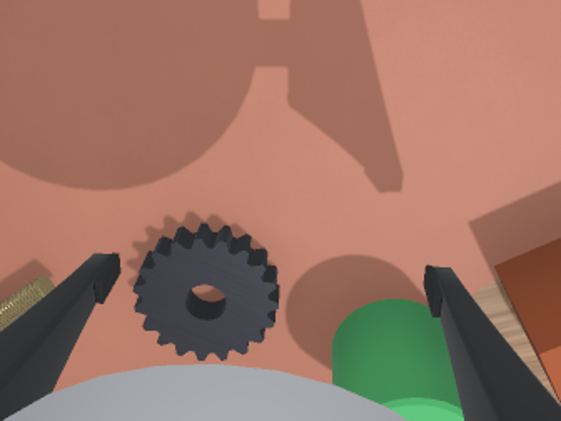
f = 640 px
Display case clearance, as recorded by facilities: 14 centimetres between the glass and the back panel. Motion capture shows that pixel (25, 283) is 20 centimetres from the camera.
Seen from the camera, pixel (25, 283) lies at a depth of 20 centimetres.
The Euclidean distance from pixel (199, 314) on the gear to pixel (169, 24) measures 8 centimetres.
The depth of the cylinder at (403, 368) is 17 centimetres.
